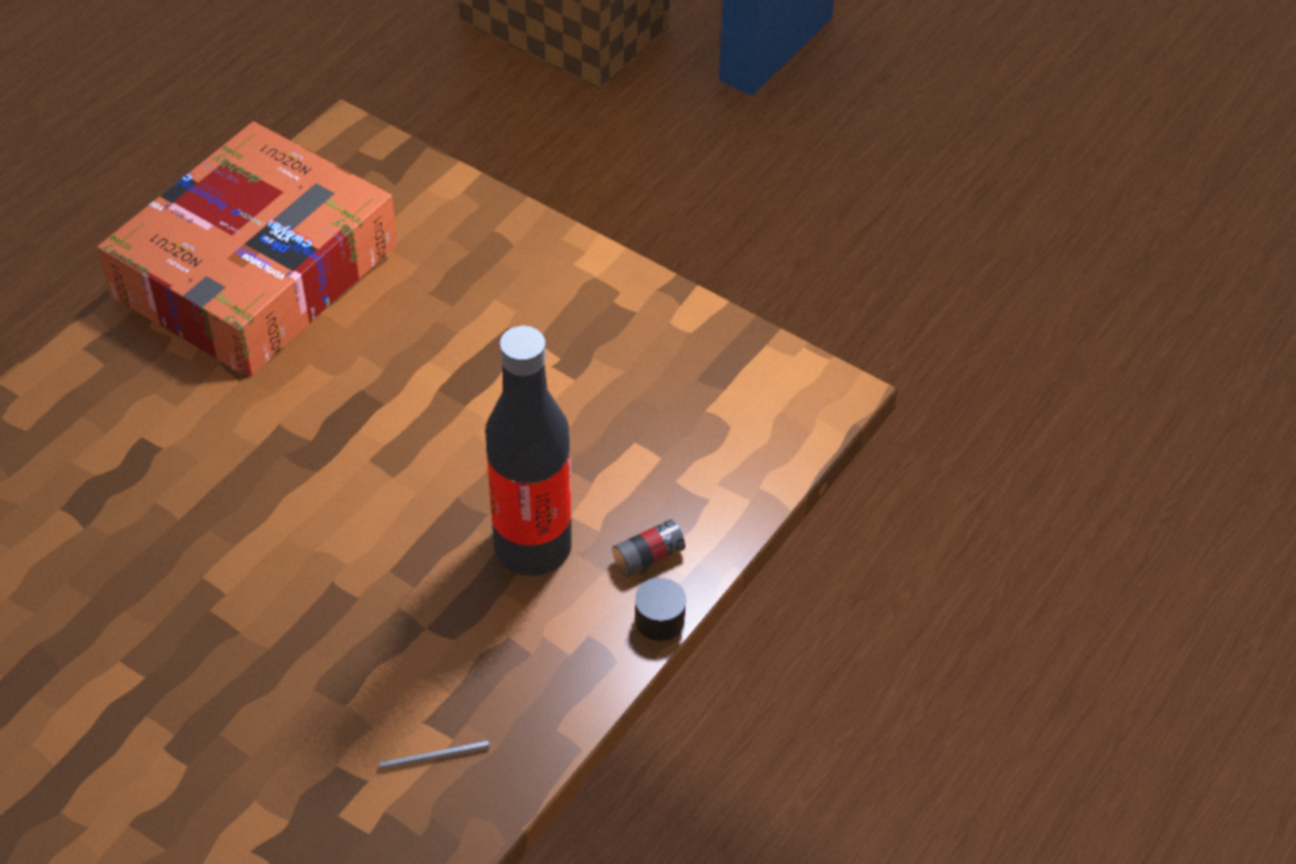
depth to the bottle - 1.4 m
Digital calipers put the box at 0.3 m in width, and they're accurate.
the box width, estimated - 0.3 m
